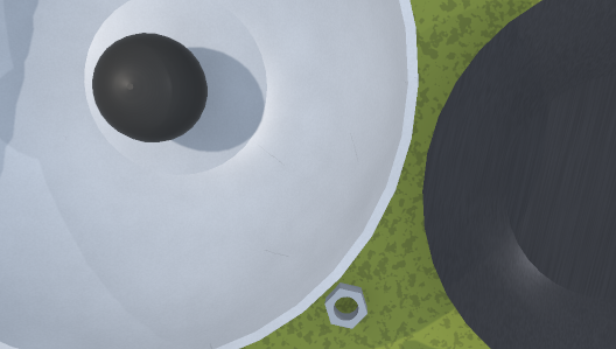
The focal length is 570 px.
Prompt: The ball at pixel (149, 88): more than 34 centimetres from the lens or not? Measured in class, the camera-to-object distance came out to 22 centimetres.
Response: No

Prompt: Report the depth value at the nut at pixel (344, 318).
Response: 26.6 centimetres

